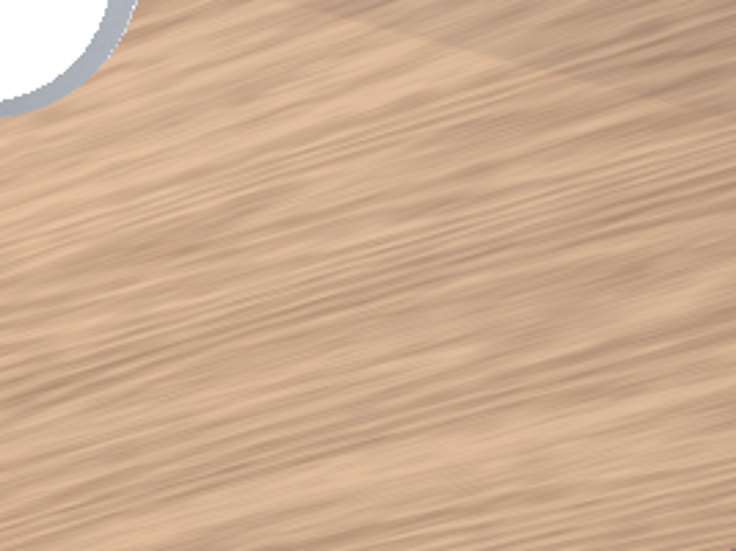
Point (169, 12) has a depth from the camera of 38 centimeters.
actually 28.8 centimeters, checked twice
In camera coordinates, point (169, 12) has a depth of 28.8 centimeters.
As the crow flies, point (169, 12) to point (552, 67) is 6.9 centimeters.
